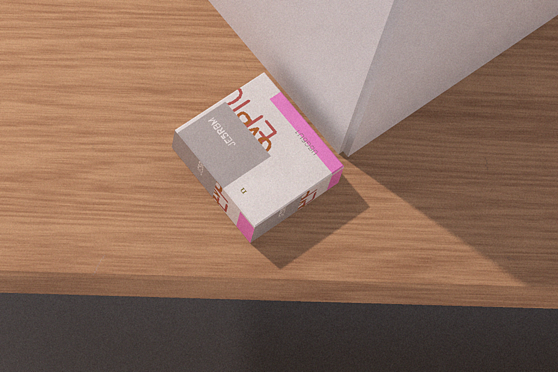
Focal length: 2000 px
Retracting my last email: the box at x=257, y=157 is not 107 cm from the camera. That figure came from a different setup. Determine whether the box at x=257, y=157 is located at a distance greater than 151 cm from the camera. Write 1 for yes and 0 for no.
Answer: 0
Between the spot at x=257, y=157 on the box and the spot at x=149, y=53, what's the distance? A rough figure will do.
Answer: about 10 cm
